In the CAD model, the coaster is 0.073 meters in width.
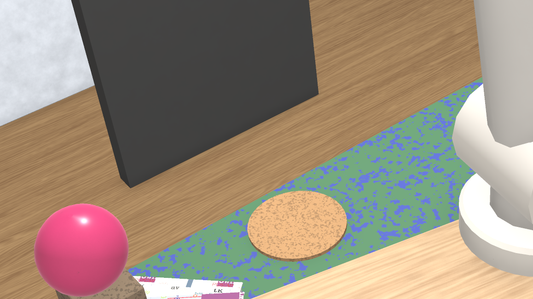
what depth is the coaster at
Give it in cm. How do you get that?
Actual span = 7.3 cm (as stated)
Endpoints: (248, 235), (346, 216)
Span in the image = √((346 - 248)² + (235 - 216)²) = 100 px
Focal length ≈ 890 px
Distance = focal length × actual span / span in the image = 890 × 7.3 / 100 = 65.0 cm
